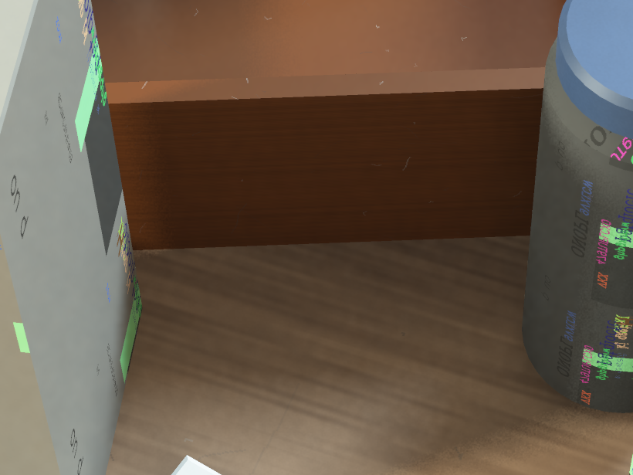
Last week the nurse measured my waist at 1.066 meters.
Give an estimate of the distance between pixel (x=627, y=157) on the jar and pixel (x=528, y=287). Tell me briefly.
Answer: Straight line: 0.098 meters.
